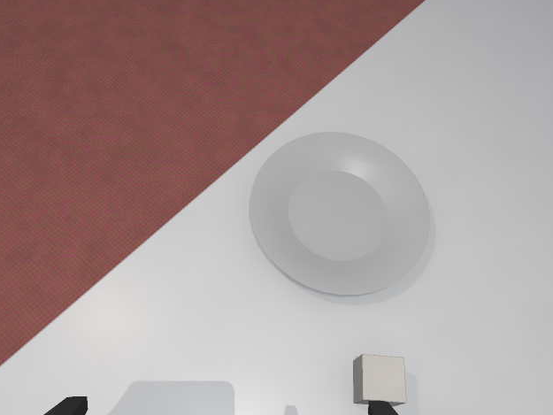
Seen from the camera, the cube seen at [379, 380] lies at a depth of 38.9 cm.
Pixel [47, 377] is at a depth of 40.3 cm.
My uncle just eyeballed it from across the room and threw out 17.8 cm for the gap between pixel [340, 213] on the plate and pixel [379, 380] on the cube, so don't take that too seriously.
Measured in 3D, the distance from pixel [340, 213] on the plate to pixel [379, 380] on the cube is 16.9 cm.
